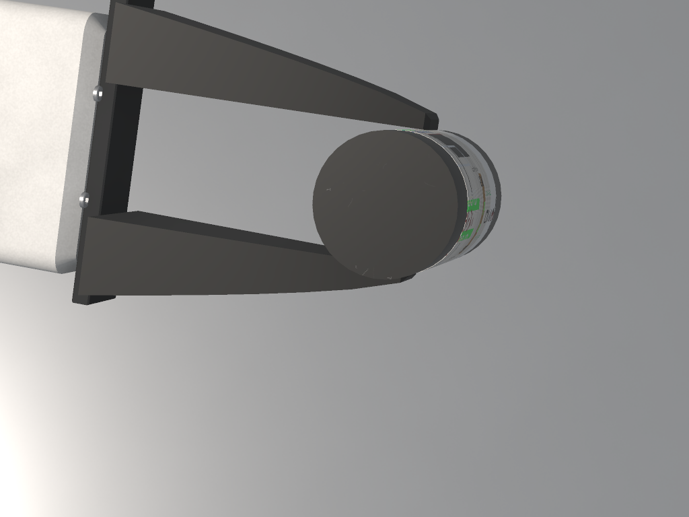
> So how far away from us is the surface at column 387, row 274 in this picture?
497 millimeters
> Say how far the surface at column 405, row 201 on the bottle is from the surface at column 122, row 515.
253 millimeters
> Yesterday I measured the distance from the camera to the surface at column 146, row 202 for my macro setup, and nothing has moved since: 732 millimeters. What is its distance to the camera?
732 millimeters
